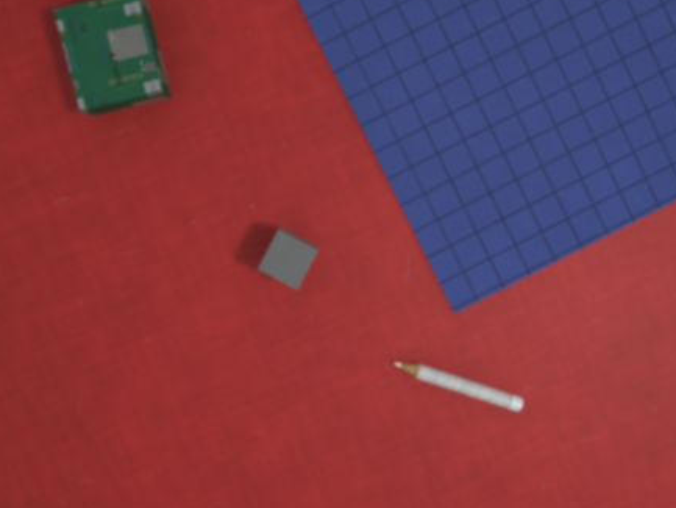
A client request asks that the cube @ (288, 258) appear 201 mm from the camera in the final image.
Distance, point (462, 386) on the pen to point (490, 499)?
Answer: That's roughly 95 mm.
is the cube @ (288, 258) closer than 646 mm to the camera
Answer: yep
